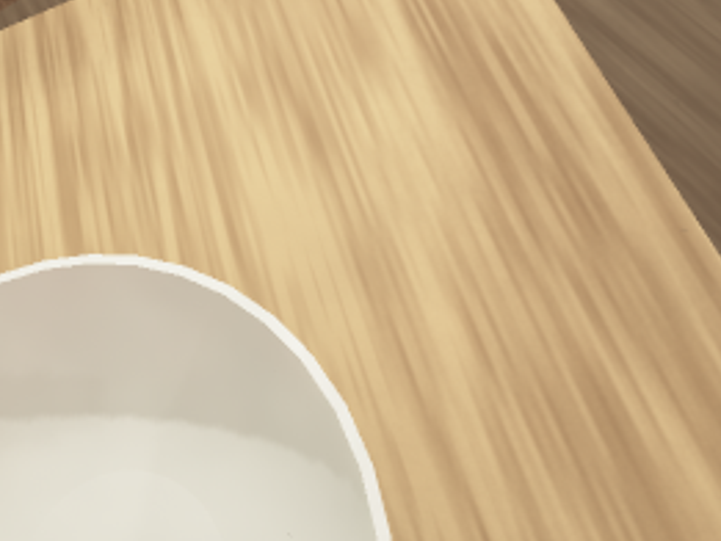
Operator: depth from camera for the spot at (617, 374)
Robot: 23.6 centimeters
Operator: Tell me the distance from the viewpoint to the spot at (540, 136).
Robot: 27.5 centimeters
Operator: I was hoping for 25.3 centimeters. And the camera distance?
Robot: 27.5 centimeters
